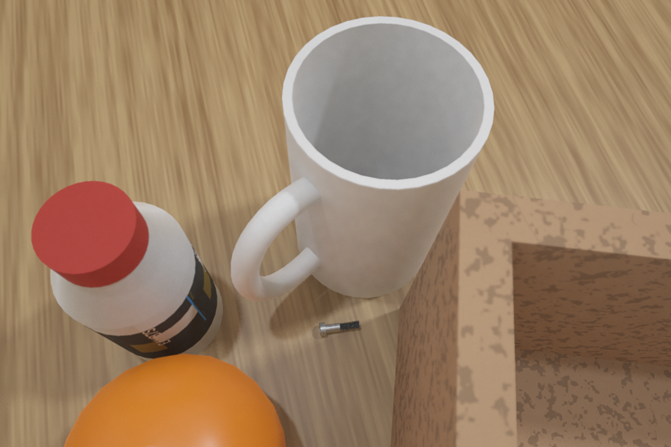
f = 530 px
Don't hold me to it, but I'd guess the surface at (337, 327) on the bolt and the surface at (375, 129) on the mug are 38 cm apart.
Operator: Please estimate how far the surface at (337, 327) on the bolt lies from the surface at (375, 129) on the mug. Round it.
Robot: 9 cm
